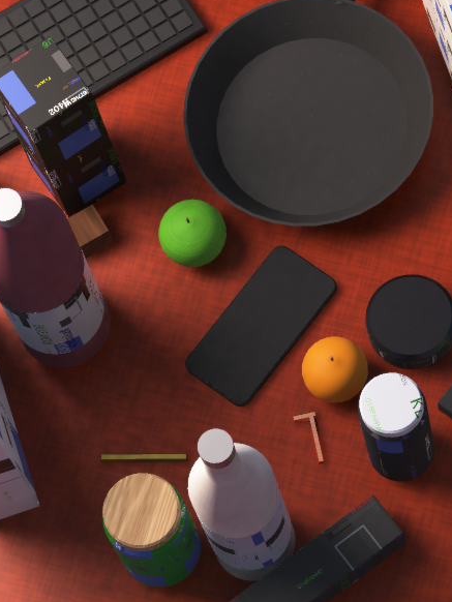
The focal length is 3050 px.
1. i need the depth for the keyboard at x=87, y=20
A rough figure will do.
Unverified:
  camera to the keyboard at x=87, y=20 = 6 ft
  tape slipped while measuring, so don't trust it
~10 ft
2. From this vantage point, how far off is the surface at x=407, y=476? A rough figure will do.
~9 ft
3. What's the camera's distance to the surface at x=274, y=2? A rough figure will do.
~10 ft
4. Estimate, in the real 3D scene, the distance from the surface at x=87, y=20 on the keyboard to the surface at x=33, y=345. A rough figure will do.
~1 ft
